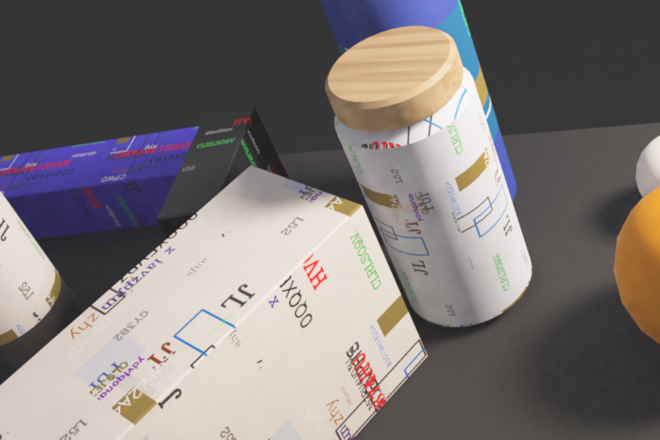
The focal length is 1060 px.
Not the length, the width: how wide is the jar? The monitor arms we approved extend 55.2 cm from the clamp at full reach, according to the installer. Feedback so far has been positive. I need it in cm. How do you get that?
Depth ~ 44.7 cm
Endpoints: (366, 199), (497, 155)
Span in the image = sqrt((497 - 366)**2 + (199 - 155)**2) = 138 px
True span = depth * span in the image / focal length = 44.7 * 138 / 1060 = 5.8 cm
